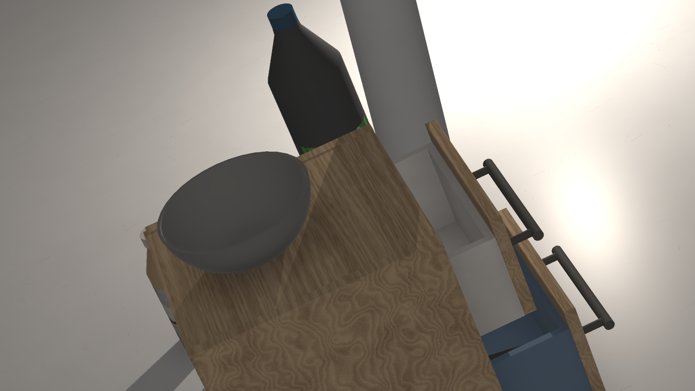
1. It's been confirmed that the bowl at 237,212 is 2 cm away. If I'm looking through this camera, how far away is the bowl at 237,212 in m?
It looks closer to 2 m, so I'd double-check that 2 cm.
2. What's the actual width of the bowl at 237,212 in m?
0.15 m
